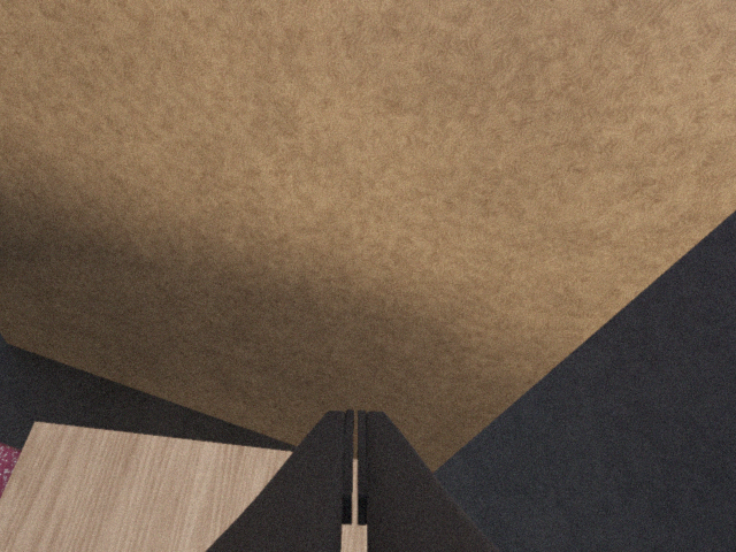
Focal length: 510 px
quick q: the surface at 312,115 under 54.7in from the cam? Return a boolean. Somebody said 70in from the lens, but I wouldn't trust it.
True
